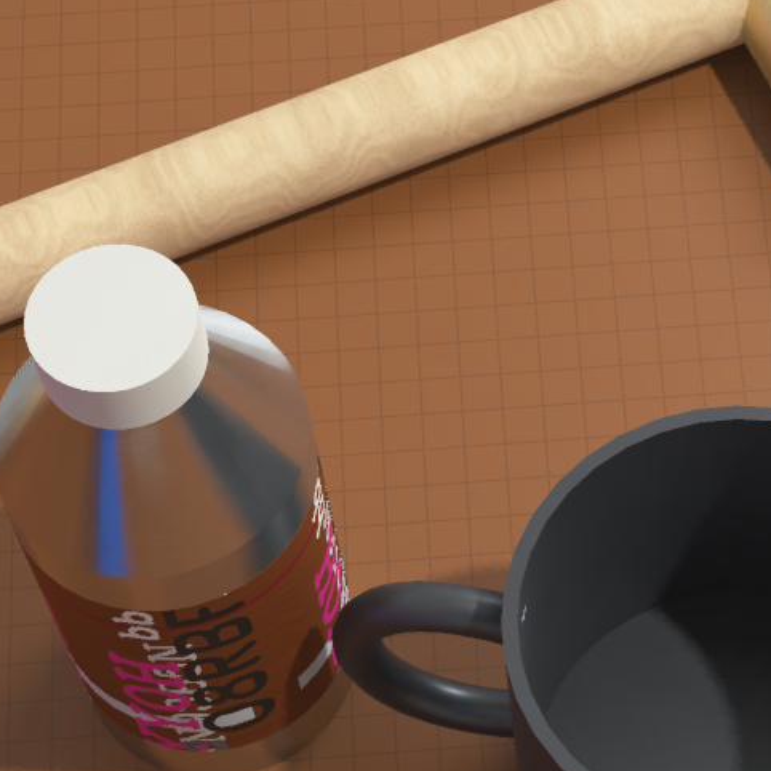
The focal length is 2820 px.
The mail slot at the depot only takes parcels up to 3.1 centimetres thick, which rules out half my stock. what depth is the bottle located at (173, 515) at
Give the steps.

True size: about 5.7 cm
Endpoints: (32, 570), (316, 448)
Size in pixels = sqrt((316 - 32)^2 + (570 - 448)^2) = 309 px
Distance = focal length * true size / size in pixels = 2820 * 5.7 / 309 = 52.0 cm
